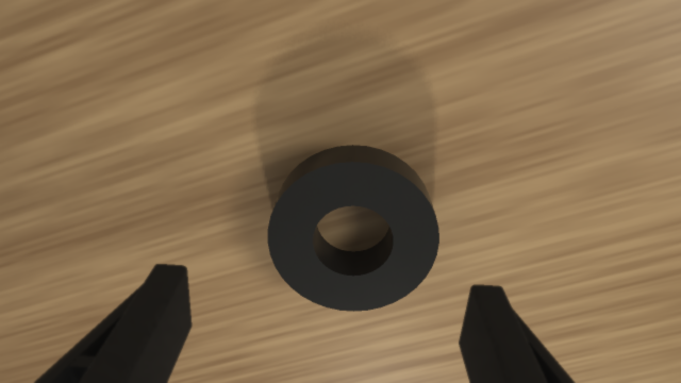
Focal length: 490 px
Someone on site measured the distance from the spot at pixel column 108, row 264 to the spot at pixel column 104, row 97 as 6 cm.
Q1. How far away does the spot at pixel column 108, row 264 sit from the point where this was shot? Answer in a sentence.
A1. Seen from the camera, the spot at pixel column 108, row 264 lies at a depth of 17 cm.

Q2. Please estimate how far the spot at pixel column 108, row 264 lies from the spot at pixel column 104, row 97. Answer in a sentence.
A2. A straight line from the spot at pixel column 108, row 264 to the spot at pixel column 104, row 97 would be 6 cm long.

